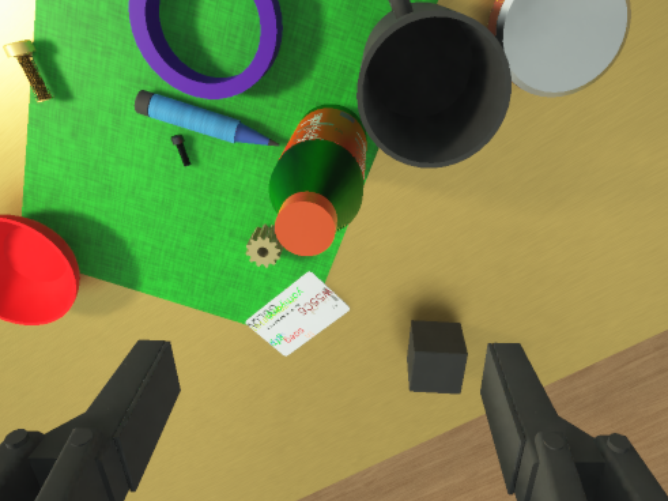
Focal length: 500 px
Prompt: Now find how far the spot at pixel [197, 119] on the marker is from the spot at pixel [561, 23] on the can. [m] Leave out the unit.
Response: 0.255

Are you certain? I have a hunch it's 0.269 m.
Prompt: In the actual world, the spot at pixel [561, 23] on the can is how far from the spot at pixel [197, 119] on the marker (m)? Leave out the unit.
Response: 0.255

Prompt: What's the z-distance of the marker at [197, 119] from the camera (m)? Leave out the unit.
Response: 0.374

